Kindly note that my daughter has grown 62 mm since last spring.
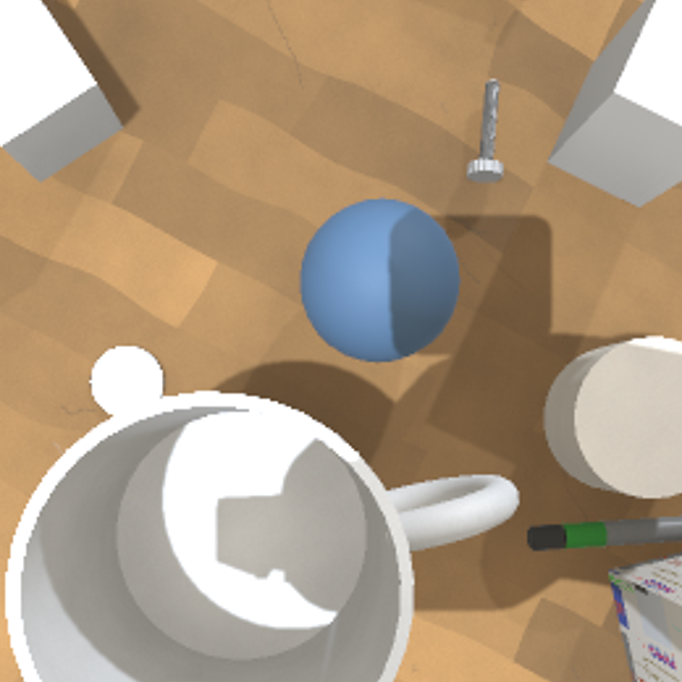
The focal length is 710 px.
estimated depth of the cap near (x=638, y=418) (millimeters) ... 221
